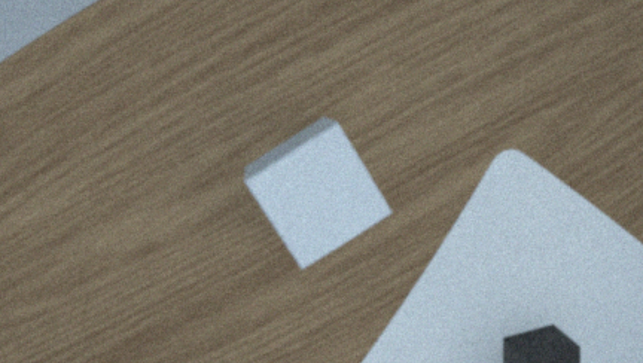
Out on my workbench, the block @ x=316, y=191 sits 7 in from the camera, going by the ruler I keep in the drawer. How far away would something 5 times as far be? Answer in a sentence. That would be 35 in.
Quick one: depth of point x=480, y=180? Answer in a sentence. The depth is 8.6 in.
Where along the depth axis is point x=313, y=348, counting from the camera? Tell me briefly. 8.7 in from the camera.
